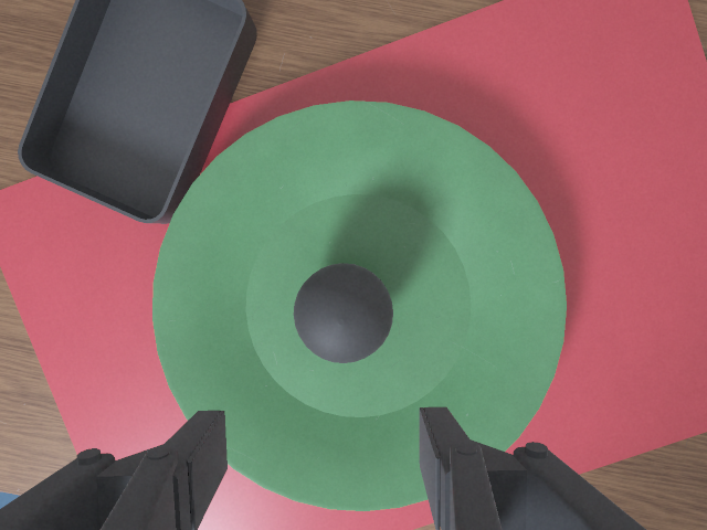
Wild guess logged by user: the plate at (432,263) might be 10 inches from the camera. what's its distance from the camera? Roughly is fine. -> Maybe 12 inches.
